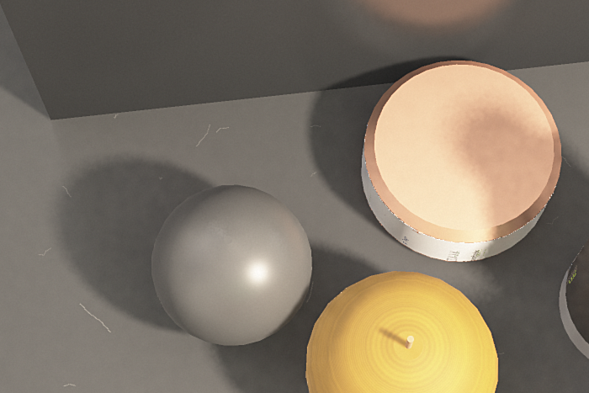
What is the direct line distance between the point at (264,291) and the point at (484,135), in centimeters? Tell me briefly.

About 12.2 cm.

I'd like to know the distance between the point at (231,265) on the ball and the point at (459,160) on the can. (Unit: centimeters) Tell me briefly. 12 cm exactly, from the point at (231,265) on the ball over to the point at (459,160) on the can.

Straight line: 12 cm.

